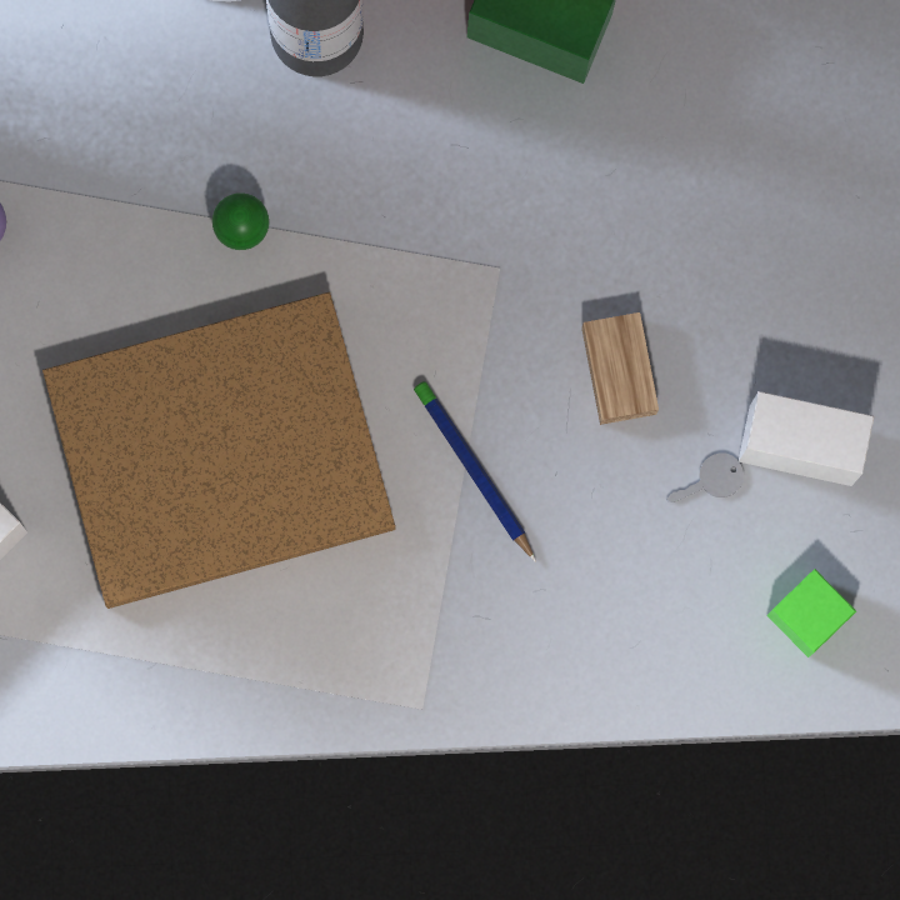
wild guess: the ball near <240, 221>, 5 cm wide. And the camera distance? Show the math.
True size ≈ 3.5 cm
Endpoints: (213, 221), (268, 221)
Size in pixels = 268 − 213 = 55 px
Focal length ≈ 3790 px
Depth = focal length × true size ÷ size in pixels = 3790 × 3.5 ÷ 55 = 241.2 cm
